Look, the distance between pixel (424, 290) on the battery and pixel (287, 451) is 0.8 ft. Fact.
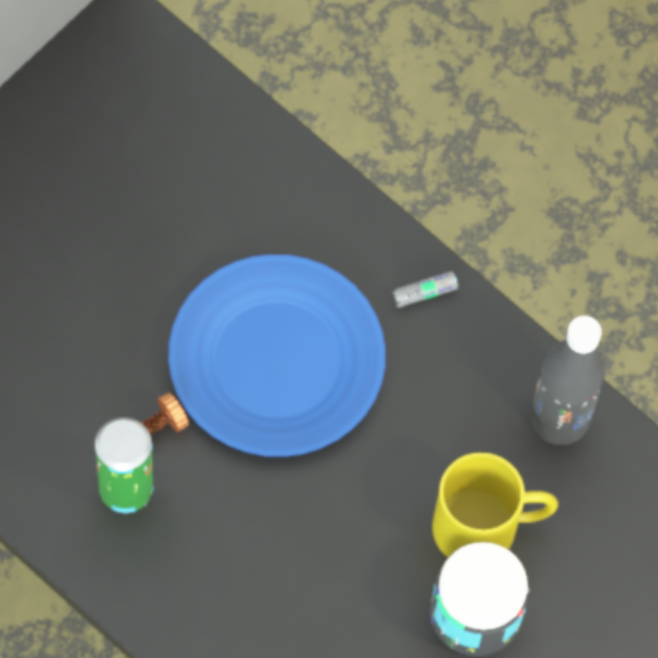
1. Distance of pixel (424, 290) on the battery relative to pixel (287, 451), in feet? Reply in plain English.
I get 0.8 ft.
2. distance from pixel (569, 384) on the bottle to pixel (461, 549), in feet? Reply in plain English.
Straight line: 0.7 ft.
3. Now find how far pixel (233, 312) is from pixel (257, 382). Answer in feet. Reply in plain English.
Straight line: 0.3 ft.
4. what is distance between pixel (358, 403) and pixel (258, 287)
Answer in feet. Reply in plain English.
It comes to 0.6 ft.
